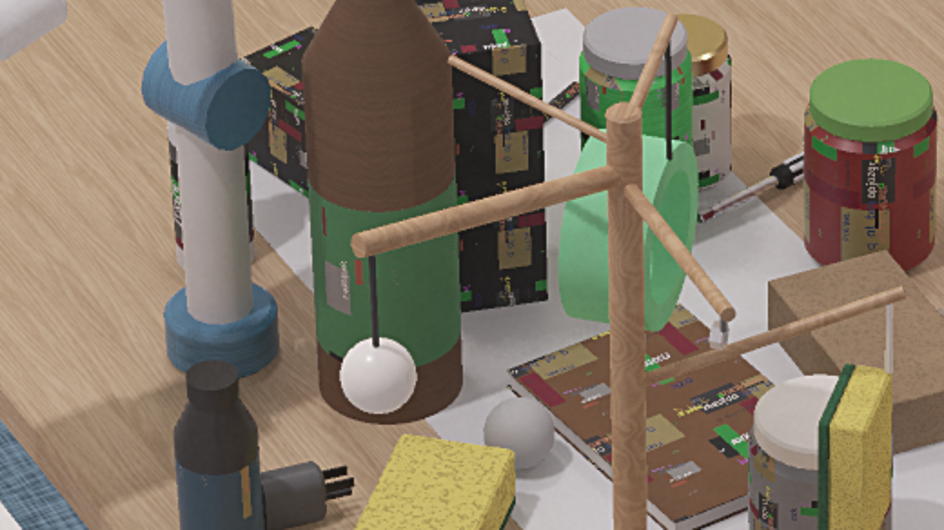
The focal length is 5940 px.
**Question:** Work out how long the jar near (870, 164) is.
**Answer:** 0.12 m.

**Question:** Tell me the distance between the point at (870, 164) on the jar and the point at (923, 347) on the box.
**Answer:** 0.14 m.

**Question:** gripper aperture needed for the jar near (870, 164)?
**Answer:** 0.08 m.

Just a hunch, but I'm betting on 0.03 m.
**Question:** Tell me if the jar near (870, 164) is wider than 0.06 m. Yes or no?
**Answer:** Yes.

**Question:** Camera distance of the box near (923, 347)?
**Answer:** 3.59 m.

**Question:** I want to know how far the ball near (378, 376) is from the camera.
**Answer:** 3.09 m.

